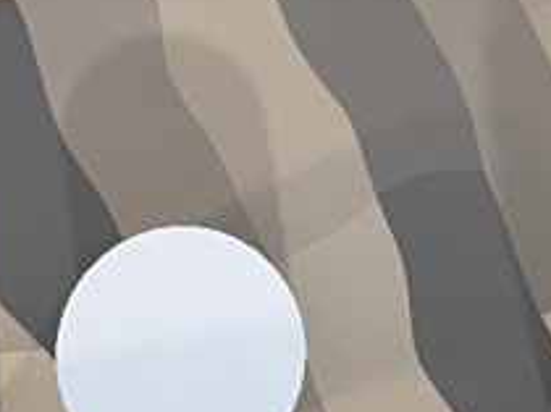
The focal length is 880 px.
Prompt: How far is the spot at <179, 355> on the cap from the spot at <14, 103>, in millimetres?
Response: Around 60 millimeters.

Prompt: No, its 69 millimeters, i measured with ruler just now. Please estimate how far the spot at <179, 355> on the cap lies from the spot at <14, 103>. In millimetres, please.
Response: I'll go with the given 69 millimeters.

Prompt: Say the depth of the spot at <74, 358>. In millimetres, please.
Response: Depth: 154 millimeters.

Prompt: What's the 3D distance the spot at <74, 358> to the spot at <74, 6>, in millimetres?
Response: It comes to 77 millimeters.

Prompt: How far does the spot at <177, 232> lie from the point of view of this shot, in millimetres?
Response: It's 156 millimeters away.

